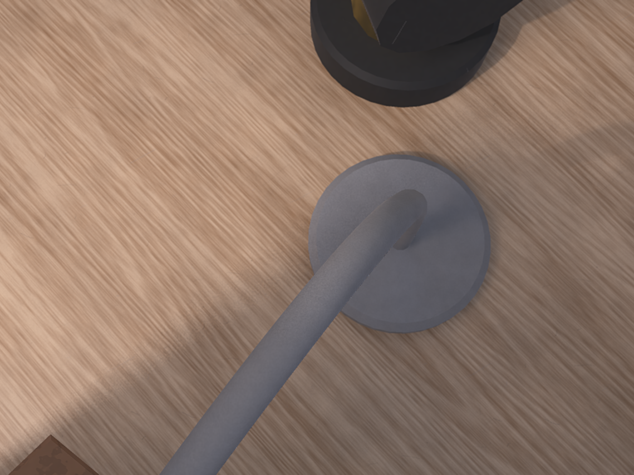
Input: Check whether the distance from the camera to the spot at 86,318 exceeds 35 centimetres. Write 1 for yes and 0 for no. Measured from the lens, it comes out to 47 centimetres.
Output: 1
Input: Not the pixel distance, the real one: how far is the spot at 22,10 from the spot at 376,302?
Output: It comes to 32 centimetres.
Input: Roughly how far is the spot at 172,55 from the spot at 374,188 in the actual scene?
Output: It comes to 17 centimetres.
